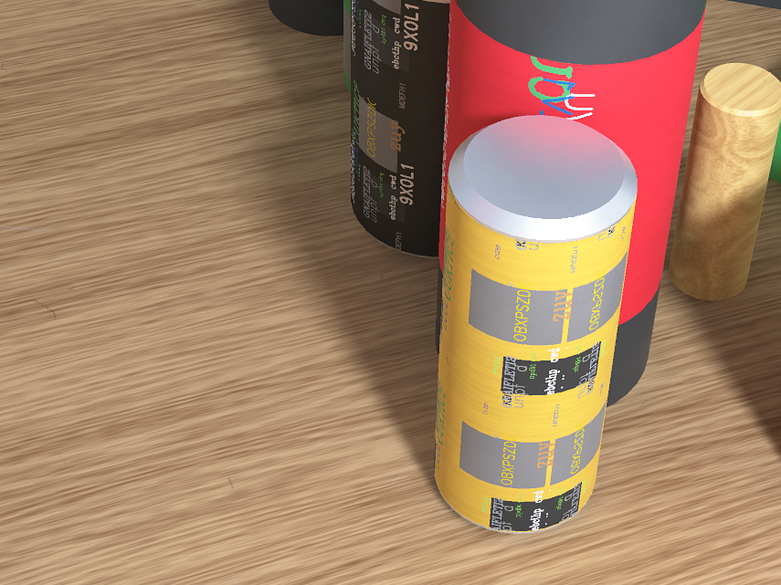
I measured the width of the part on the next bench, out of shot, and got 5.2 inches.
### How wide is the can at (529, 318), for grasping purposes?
2 inches

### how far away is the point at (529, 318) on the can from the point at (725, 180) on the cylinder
5.5 inches

